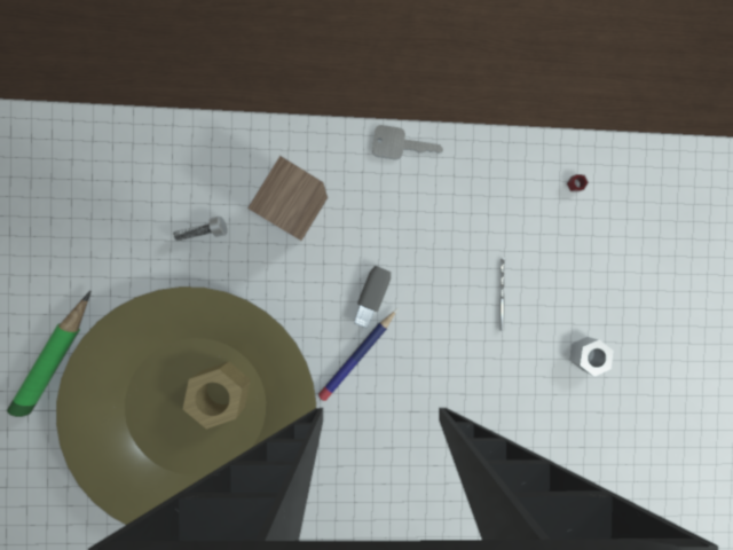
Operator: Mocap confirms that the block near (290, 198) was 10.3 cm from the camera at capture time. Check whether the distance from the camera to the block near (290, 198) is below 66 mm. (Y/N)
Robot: N
